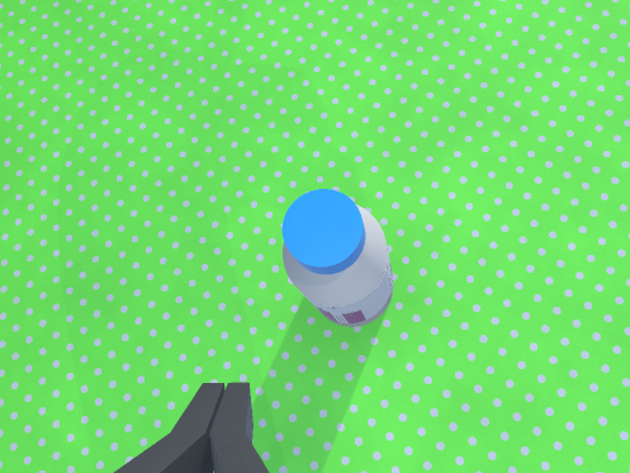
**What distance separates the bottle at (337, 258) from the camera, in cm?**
It's roughly 22 centimetres from the lens.

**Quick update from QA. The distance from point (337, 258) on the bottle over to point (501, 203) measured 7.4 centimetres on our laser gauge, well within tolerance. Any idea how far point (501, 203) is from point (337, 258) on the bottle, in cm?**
It comes to 7.4 centimetres.

